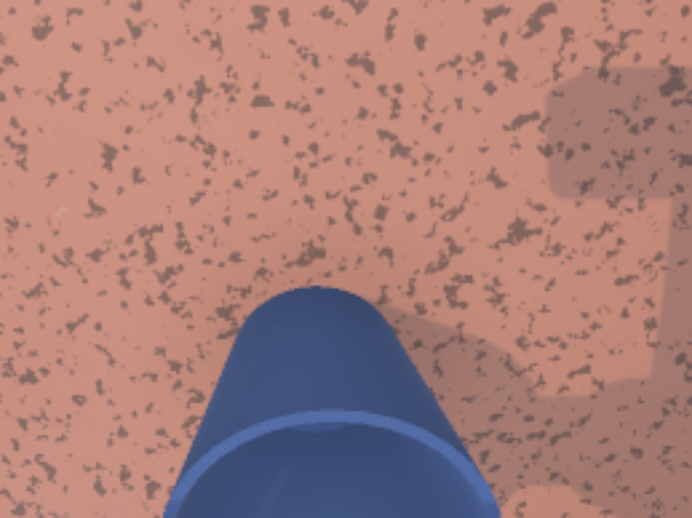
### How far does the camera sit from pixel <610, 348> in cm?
28.6 cm

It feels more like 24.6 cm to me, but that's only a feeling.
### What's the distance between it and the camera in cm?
28.6 cm

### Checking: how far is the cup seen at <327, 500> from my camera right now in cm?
25.7 cm

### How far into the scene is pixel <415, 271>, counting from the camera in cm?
27.1 cm

